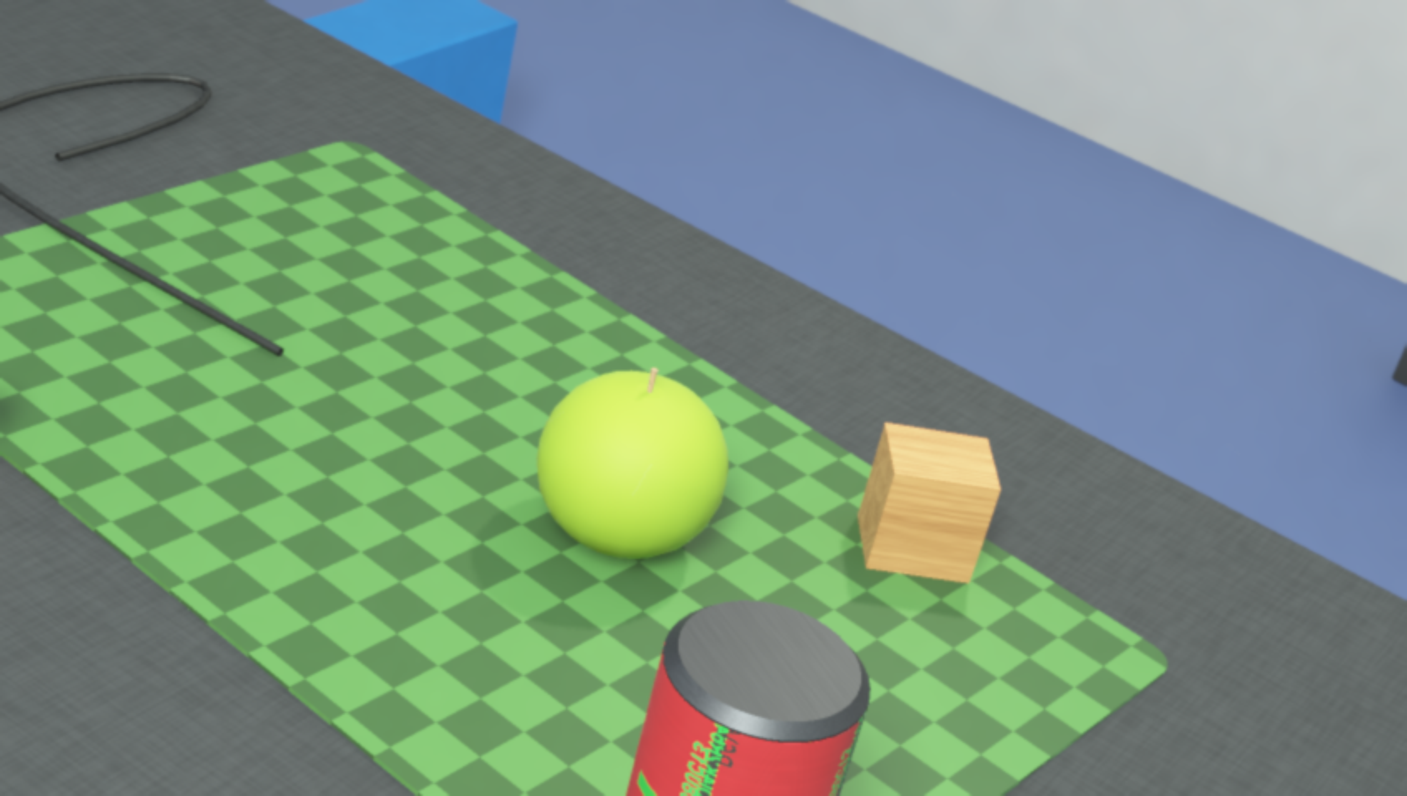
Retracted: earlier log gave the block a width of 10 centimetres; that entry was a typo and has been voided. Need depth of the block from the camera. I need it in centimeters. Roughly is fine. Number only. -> 97
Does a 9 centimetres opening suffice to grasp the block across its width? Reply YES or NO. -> YES
